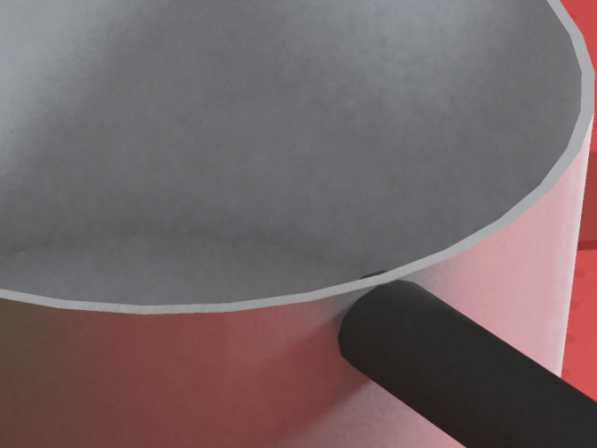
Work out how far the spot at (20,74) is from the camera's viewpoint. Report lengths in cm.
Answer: 80.2
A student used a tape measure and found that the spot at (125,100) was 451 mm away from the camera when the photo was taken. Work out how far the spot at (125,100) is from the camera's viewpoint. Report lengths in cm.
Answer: 45.1
